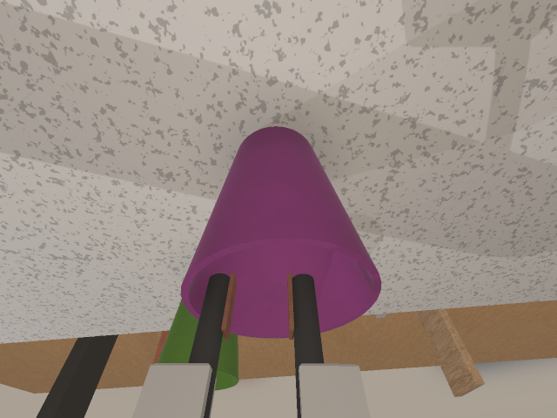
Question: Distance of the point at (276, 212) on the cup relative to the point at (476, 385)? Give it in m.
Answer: roughly 2.373 meters

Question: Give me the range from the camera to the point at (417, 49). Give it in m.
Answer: Roughly 0.143 meters from the viewpoint.

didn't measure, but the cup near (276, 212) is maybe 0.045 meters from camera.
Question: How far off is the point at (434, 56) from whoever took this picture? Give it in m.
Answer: 0.145 meters.

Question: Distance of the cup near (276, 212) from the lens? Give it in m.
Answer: 0.092 meters, roughly.

